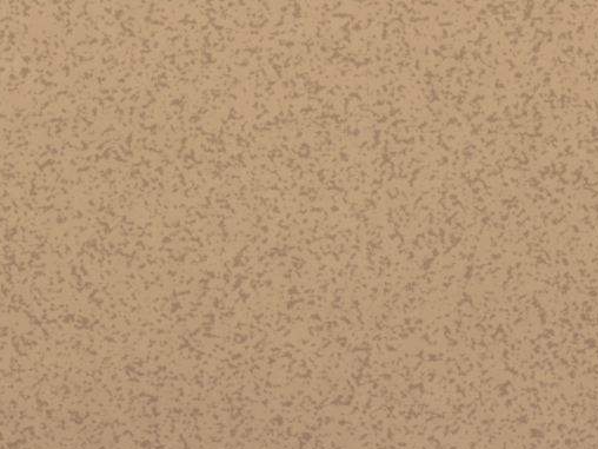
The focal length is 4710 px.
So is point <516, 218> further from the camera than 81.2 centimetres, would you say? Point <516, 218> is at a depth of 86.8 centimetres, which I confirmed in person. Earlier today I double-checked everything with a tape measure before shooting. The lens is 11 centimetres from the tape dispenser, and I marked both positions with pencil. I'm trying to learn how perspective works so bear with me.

Yes

